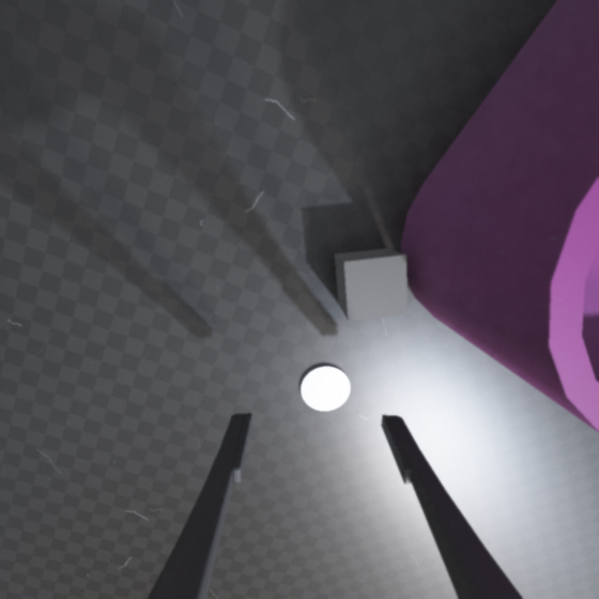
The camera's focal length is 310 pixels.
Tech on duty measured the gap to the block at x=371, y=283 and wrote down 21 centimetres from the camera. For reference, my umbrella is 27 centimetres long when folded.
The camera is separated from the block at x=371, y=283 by 21 centimetres.
